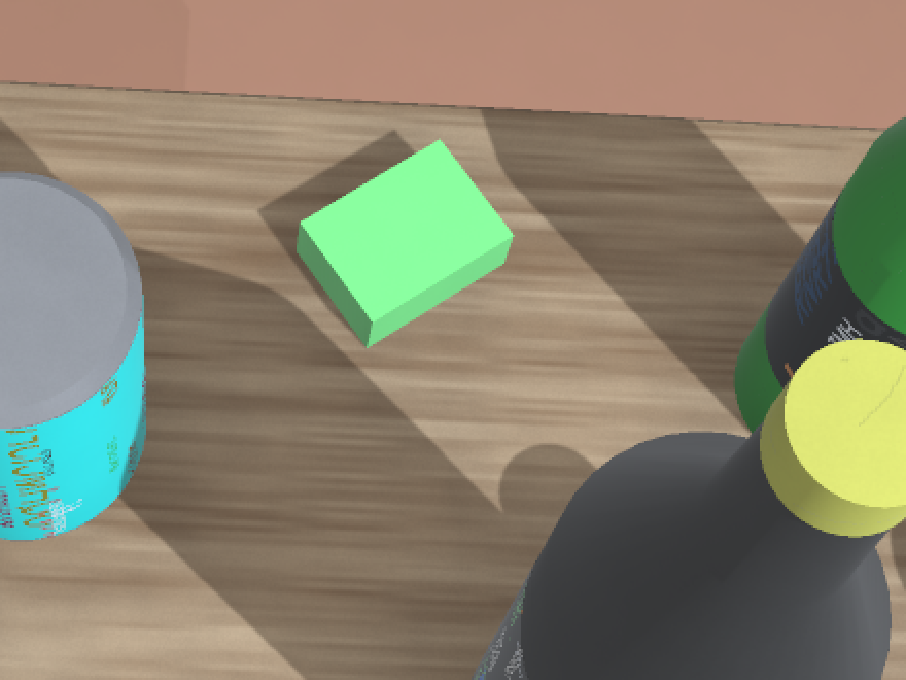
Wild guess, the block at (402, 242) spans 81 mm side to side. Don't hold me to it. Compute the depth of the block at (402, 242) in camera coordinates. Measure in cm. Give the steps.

Physical span ≈ 5.9 cm
Opposite edges: (325, 290), (481, 193)
Span in pixels = √((481 − 325)² + (290 − 193)²) = 184 px
Focal length ≈ 2170 px
Depth = focal length × physical span / span in pixels = 2170 × 5.9 / 184 = 69.6 cm
